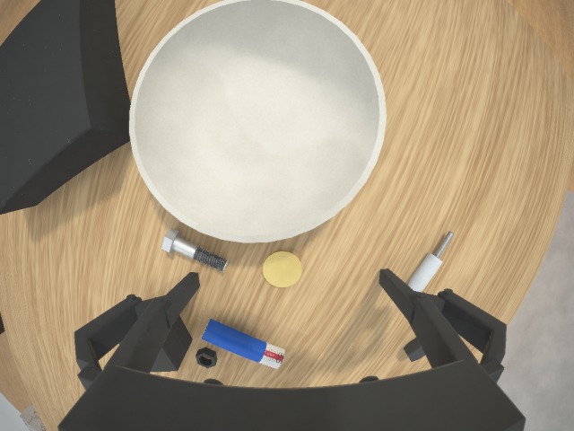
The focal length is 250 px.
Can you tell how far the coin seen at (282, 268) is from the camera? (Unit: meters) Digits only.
0.135
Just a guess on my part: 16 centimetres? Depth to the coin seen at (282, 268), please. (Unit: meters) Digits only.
0.135
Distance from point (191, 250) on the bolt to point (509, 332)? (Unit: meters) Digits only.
0.578
